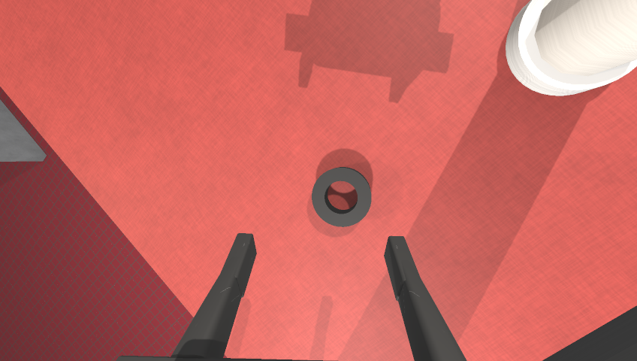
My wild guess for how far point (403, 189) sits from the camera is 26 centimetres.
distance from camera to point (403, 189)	22.9 centimetres.
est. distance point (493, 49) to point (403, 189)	14.5 centimetres.
